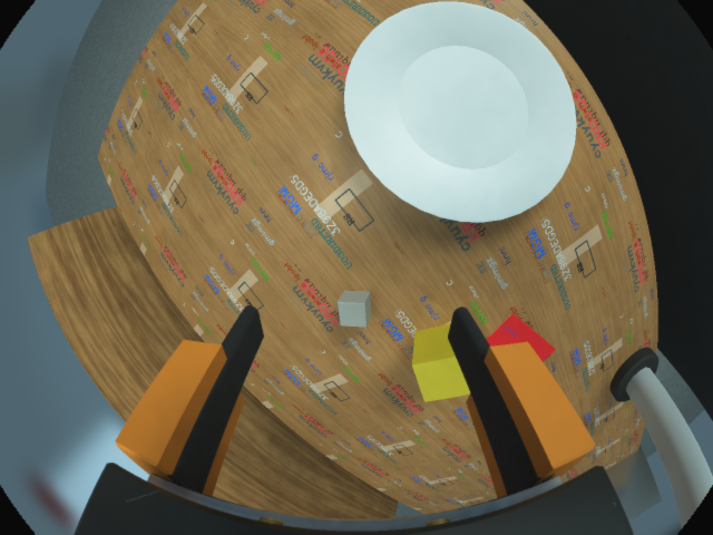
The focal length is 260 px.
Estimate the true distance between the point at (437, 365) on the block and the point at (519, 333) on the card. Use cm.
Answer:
about 10.4cm
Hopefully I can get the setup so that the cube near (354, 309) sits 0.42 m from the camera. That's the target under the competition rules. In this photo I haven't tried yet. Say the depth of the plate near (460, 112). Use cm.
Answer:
about 17cm
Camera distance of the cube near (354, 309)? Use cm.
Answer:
about 23.1cm
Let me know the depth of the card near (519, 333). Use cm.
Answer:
about 22.7cm
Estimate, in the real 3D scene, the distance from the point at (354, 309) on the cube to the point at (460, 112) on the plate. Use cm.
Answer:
about 19.2cm
